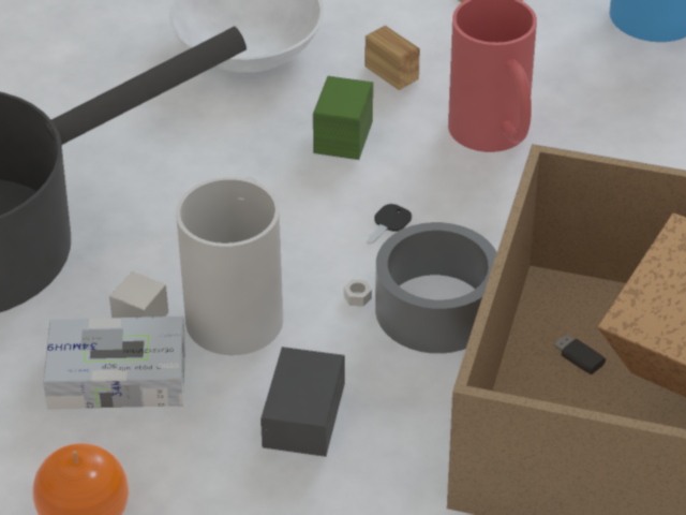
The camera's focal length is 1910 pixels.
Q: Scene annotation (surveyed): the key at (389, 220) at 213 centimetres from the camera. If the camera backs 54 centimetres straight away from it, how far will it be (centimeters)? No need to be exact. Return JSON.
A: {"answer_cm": 267}
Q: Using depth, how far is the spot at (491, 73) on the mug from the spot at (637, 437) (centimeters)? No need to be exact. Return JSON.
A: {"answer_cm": 58}
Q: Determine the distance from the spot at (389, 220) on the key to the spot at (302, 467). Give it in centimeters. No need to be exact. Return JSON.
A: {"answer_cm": 37}
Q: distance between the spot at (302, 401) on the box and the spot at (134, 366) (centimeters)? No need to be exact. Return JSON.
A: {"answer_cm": 18}
